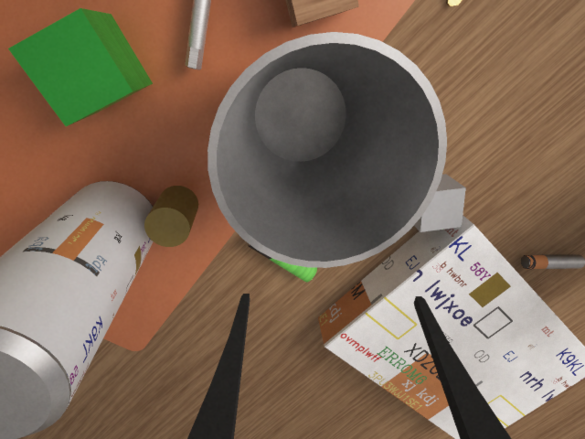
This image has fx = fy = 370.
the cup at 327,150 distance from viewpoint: 22.8 centimetres
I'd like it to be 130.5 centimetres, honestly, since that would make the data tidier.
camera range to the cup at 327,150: 22.8 centimetres
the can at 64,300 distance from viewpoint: 13.6 centimetres
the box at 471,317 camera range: 26.2 centimetres
